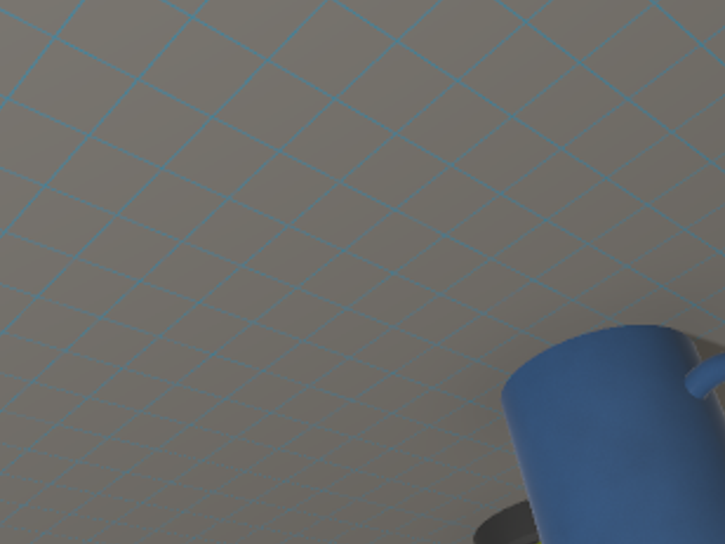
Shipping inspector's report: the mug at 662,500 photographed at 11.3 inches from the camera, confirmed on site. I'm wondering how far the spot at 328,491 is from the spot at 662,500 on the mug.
about 5.6 inches

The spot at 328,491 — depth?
about 15.3 inches

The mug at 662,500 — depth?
11.3 inches

